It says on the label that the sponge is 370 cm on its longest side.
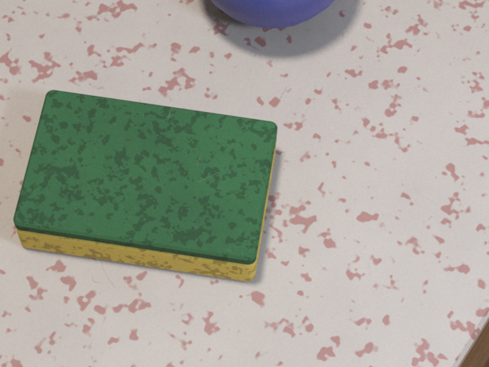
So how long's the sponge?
About 9.8 cm, going by the photo. Is 370 cm a typo?
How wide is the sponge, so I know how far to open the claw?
6.7 cm.
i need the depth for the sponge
52.1 cm.
